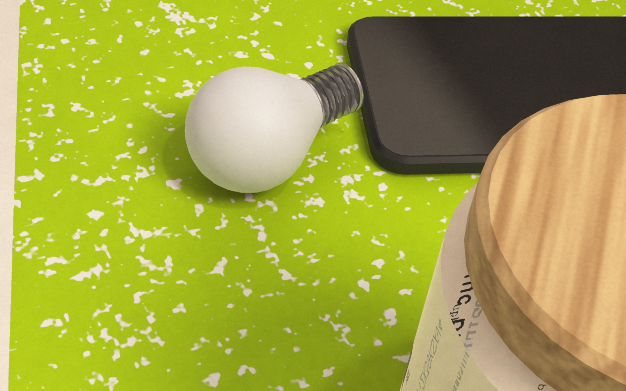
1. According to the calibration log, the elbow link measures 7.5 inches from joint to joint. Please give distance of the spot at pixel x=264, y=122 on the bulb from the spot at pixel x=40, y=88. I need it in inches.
3.6 inches.
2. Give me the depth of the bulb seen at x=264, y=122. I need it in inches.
13.2 inches.
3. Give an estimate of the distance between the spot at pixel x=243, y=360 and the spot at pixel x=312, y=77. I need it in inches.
3.8 inches.
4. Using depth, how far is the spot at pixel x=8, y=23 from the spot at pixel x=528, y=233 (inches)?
9.9 inches.
